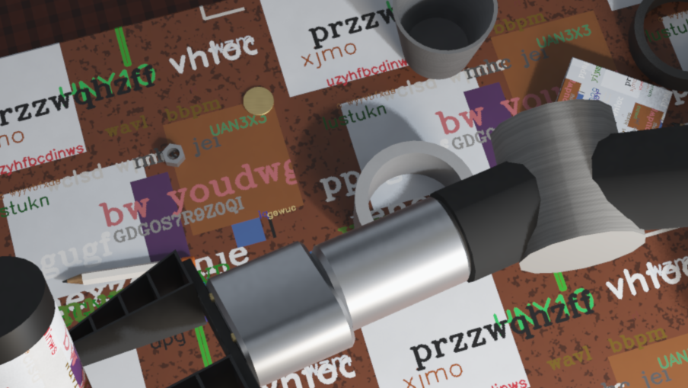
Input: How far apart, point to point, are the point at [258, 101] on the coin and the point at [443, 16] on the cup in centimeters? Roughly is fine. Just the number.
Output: 17
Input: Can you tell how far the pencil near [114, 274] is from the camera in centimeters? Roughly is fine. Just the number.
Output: 106
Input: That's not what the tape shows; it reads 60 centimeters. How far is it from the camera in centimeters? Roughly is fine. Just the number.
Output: 60
